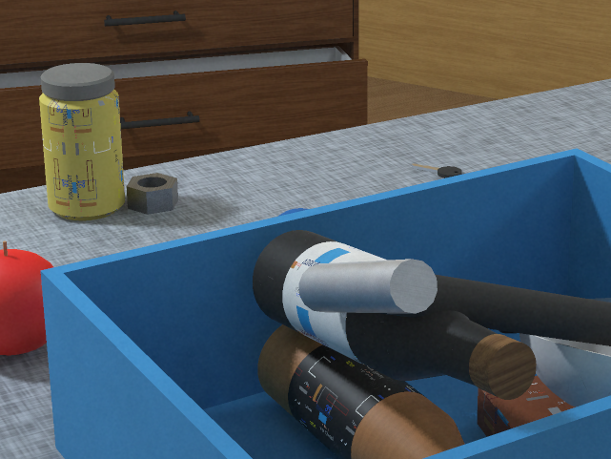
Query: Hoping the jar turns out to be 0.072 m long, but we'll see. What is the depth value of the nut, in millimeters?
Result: 1291 mm
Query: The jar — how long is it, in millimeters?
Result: 128 mm
